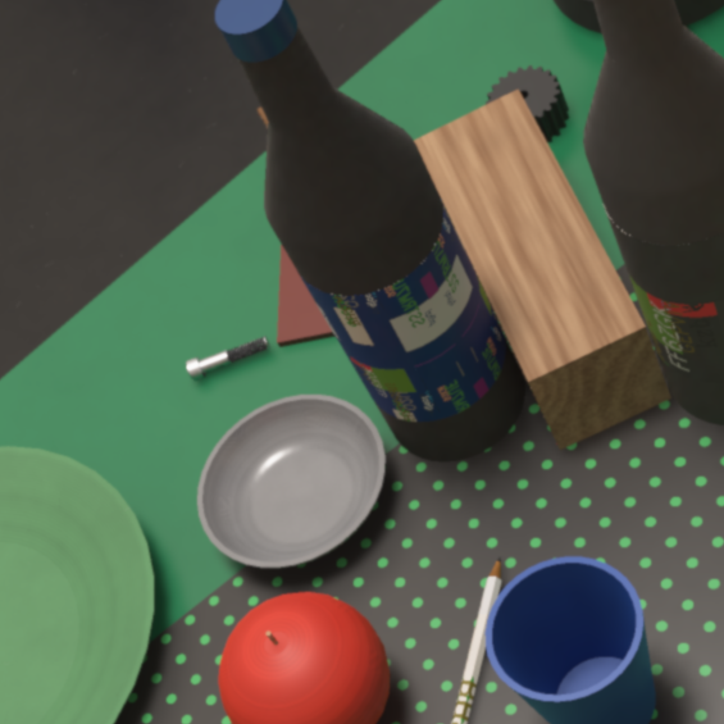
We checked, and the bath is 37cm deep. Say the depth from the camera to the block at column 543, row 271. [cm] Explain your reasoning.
Physical size ≈ 6.1 cm
Edges: (487, 294), (598, 241)
Size in pixels = √((598 − 487)² + (294 − 241)²) = 123 px
Focal length ≈ 1950 px
Distance = focal length × physical size ÷ size in pixels = 1950 × 6.1 ÷ 123 = 96.7 cm
